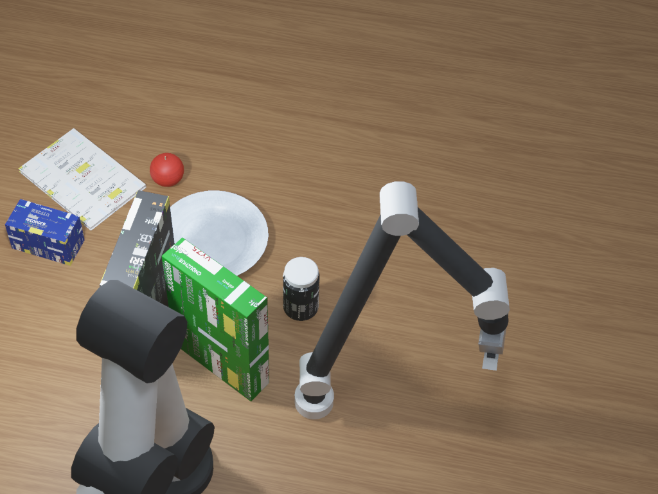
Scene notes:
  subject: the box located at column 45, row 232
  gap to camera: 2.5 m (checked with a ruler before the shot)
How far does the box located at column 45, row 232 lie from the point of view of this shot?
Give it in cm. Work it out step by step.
Depth ~ 250.0 cm (as stated)
Answer: 250.0 cm
